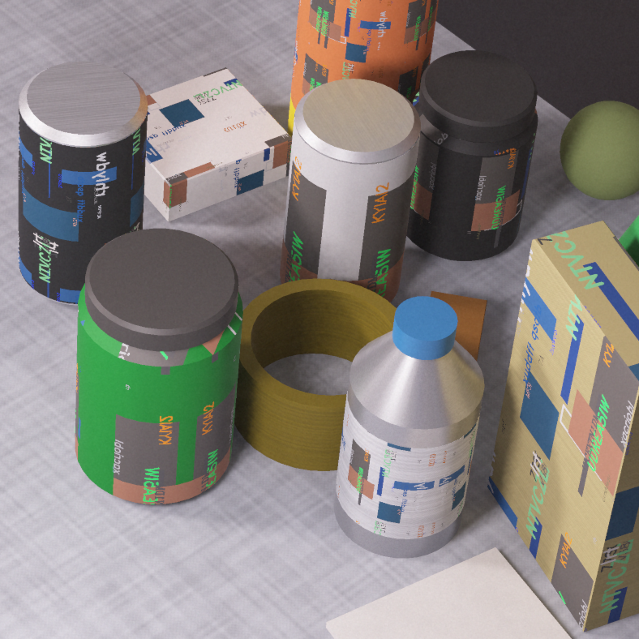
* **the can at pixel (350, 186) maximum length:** 0.11 meters
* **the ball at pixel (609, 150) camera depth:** 1.54 meters
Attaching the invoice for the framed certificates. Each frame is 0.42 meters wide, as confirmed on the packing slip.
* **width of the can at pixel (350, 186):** 0.06 meters
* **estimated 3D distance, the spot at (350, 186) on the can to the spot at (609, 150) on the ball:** 0.19 meters
